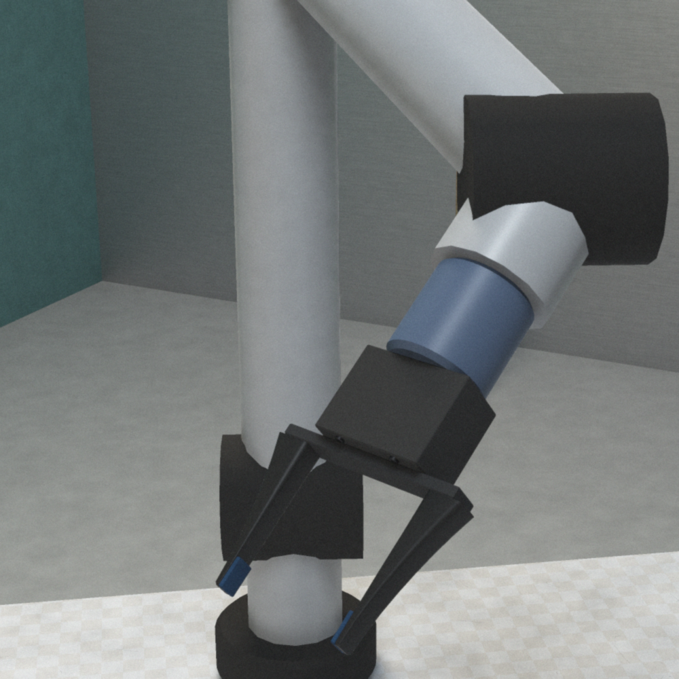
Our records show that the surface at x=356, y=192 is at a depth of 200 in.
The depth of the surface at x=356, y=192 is 200 in.
